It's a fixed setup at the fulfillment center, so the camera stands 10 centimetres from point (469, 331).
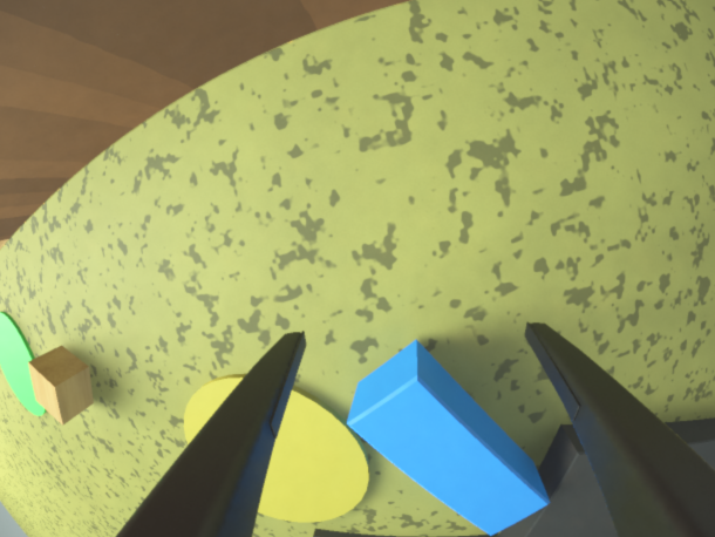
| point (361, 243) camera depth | 9.9 centimetres |
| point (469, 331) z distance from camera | 10 centimetres |
